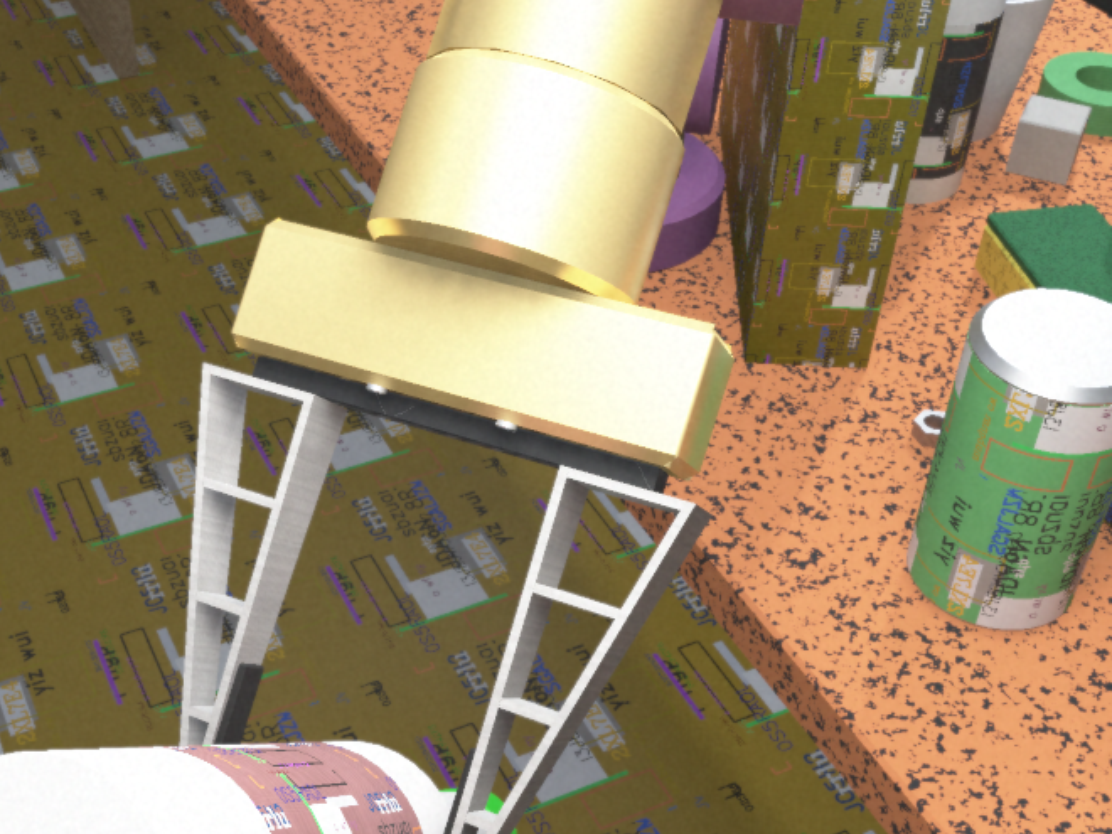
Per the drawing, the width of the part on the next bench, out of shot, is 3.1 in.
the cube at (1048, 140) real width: 1.3 in.
